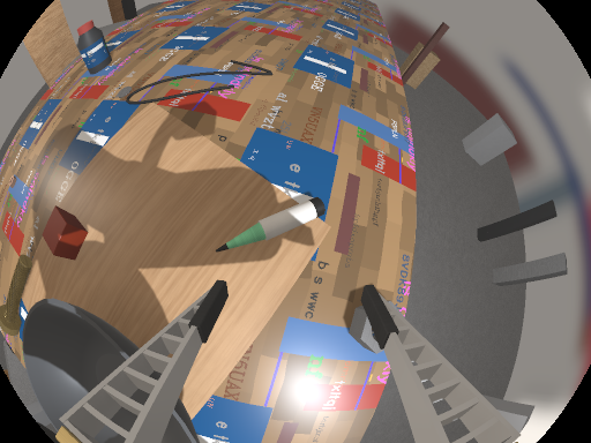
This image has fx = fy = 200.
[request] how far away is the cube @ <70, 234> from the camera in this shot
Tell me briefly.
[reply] Somewhere near 9.5 cm.
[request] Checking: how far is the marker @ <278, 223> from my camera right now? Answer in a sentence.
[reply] Its depth is about 14.3 cm.
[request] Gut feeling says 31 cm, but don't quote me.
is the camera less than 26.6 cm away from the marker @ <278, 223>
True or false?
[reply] true
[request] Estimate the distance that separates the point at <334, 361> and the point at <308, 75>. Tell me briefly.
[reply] approx 32.3 cm
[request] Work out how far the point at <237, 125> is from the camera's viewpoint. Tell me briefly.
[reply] 17.8 cm, roughly.
